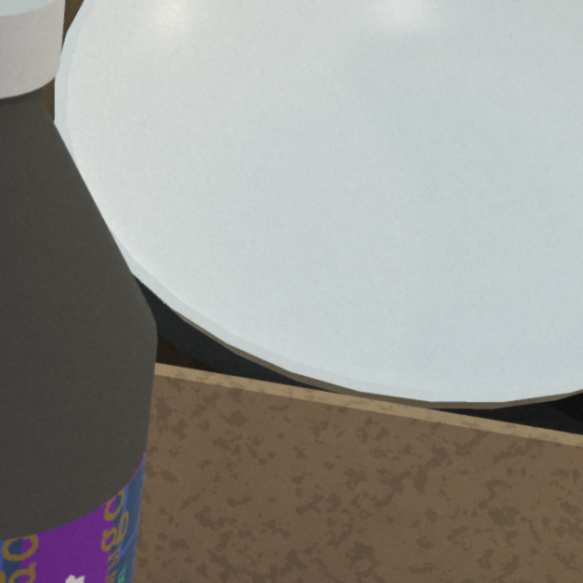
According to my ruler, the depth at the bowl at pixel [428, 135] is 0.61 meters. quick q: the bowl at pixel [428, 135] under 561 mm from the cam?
No.
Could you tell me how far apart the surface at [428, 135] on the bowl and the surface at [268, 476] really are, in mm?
Approx. 149 mm.
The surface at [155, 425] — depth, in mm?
Approx. 484 mm.
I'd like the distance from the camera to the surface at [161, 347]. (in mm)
Approx. 621 mm.
